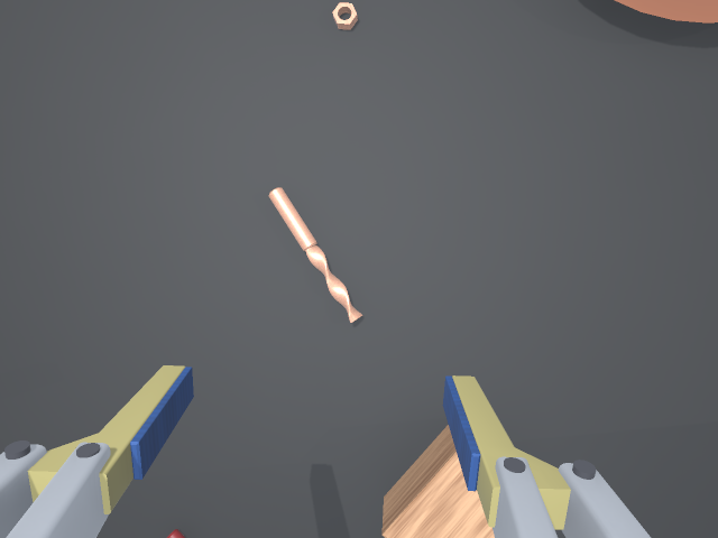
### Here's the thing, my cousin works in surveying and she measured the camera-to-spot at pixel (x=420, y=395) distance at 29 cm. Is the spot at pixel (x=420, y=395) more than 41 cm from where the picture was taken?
No

